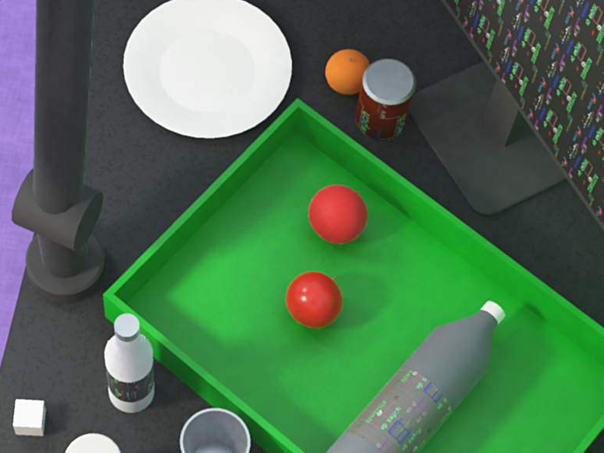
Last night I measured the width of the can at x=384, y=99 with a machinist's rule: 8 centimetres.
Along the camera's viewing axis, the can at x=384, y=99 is 251 centimetres out.
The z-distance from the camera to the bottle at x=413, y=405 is 231 centimetres.
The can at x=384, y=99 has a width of 8 centimetres.
